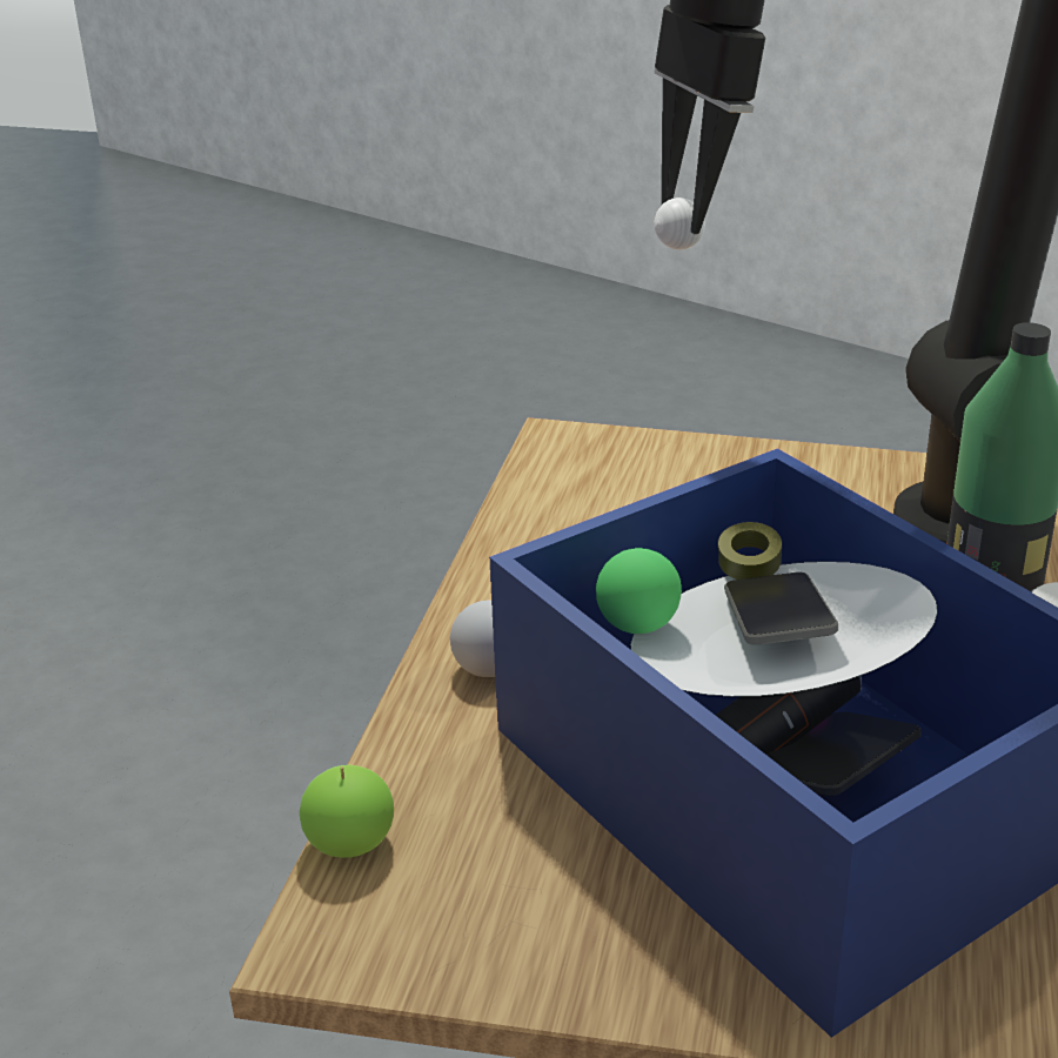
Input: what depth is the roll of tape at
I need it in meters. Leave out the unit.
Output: 1.269
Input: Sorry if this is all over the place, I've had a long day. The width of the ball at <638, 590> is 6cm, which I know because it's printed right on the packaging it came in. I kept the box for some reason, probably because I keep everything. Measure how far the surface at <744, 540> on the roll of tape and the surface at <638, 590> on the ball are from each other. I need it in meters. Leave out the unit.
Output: 0.15
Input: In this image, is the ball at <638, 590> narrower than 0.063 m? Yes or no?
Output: yes
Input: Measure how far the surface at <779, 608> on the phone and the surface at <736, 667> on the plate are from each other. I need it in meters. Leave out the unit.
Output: 0.054
